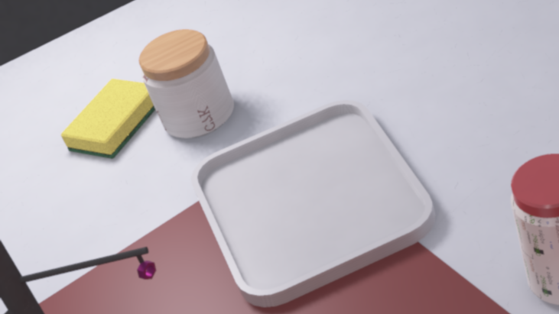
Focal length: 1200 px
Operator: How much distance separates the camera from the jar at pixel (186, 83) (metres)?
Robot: 1.3
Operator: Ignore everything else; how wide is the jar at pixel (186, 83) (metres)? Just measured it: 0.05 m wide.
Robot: 0.05
